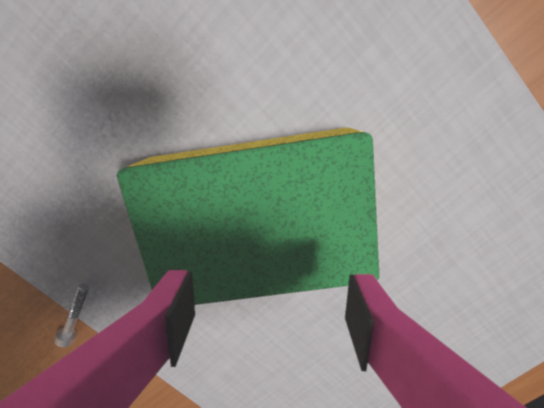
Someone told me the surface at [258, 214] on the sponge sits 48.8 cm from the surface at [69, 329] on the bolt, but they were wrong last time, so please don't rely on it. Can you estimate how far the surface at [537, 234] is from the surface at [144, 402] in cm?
About 28 cm, straight-line.

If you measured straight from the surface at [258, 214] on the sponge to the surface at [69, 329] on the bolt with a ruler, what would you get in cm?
Roughly 15.1 cm in a straight line.

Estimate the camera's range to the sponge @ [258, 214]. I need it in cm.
The depth is 13.8 cm.

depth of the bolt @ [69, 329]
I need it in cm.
It's roughly 19.1 cm from the lens.

